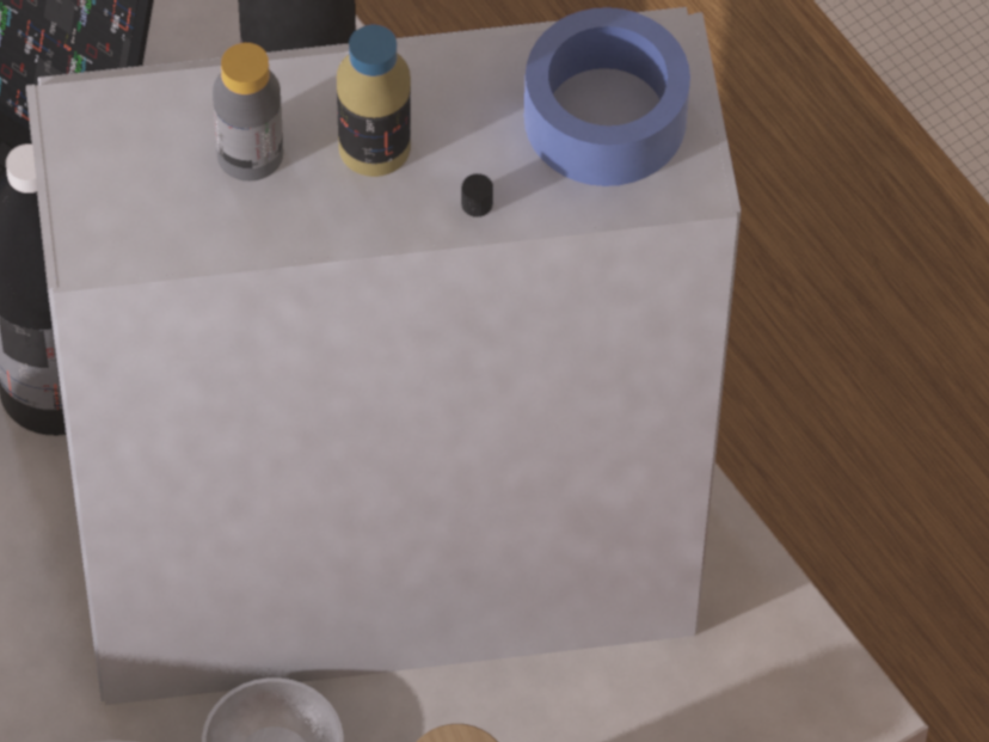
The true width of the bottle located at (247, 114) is 0.04 meters.
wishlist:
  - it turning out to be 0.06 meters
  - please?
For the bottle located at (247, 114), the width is 0.04 meters.
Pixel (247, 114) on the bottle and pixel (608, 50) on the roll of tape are 0.25 meters apart.
